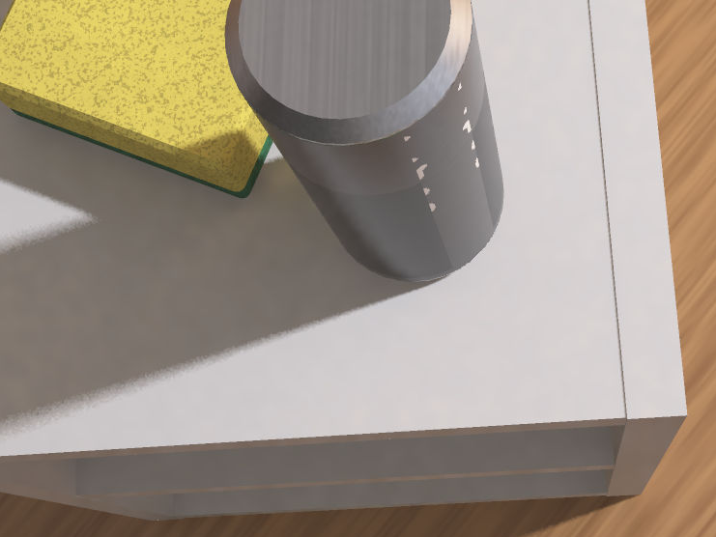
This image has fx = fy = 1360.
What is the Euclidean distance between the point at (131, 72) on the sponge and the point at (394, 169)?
~13.1 centimetres
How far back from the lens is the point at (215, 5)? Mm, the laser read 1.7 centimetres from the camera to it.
About 40.2 centimetres, going by the photo. Is 1.7 centimetres a typo?
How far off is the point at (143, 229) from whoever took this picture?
~42.3 centimetres
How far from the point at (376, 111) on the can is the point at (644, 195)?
~14.8 centimetres
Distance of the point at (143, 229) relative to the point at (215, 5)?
~7.3 centimetres
